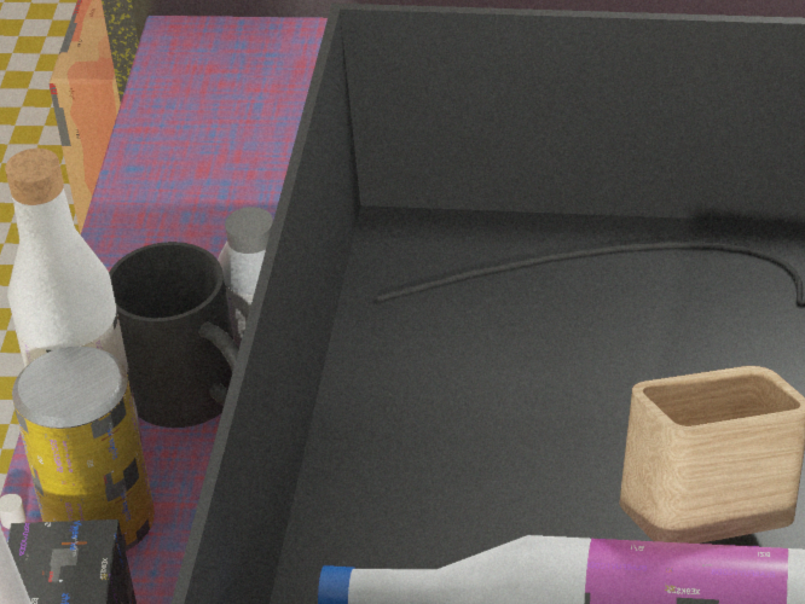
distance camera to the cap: 4.9 feet
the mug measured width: 0.2 feet
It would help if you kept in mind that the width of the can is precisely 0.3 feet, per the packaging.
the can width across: 0.3 feet
